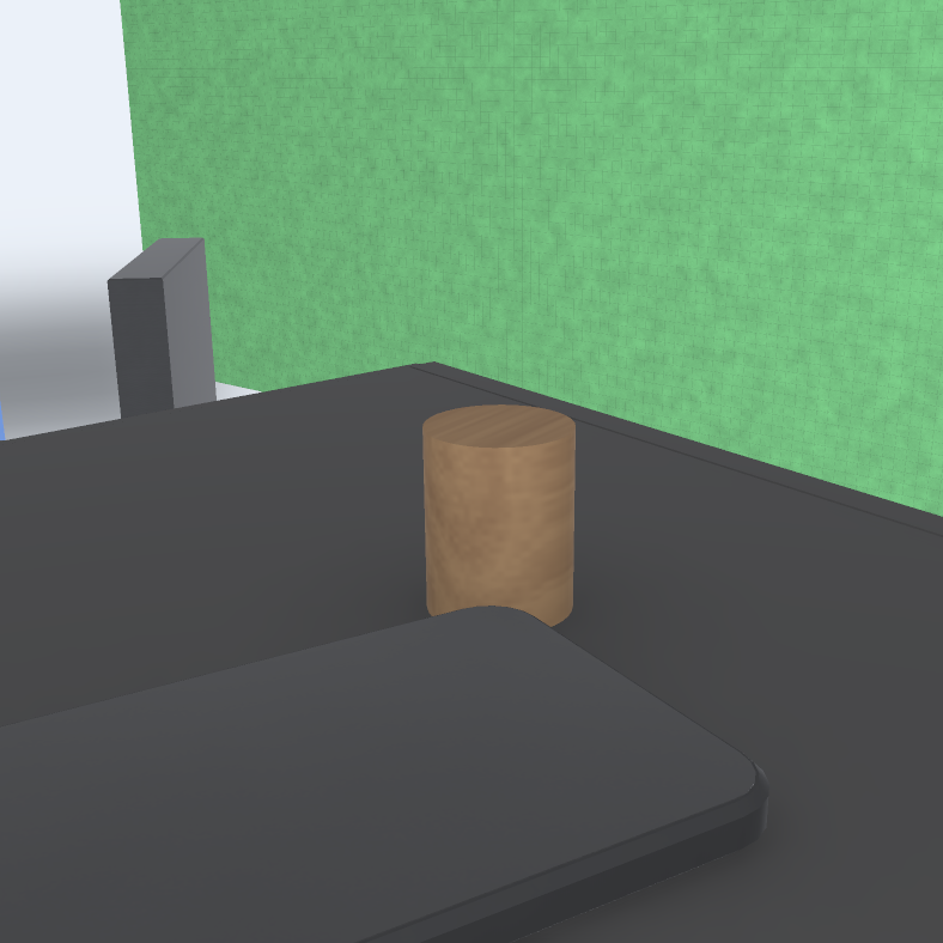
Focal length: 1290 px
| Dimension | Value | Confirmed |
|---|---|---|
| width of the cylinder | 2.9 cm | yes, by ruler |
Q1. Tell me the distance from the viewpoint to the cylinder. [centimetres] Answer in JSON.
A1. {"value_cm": 24.4}

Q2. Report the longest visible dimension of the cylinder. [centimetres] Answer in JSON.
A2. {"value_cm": 4.1}

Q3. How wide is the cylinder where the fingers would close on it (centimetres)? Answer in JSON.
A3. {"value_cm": 2.9}

